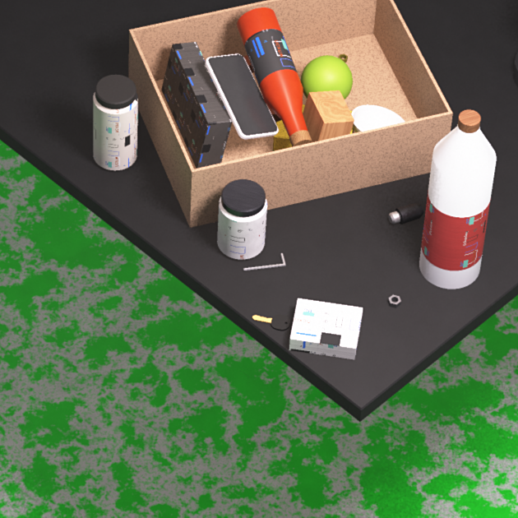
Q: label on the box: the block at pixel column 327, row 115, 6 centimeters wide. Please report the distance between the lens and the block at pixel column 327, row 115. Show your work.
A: Physical size ≈ 6.0 cm (given)
Opposite edges: (304, 118), (348, 109)
Size in pixels = √((348 − 304)² + (118 − 109)²) = 45 px
Focal length ≈ 3030 px
Depth = focal length × physical size / size in pixels = 3030 × 6.0 / 45 = 404.0 cm
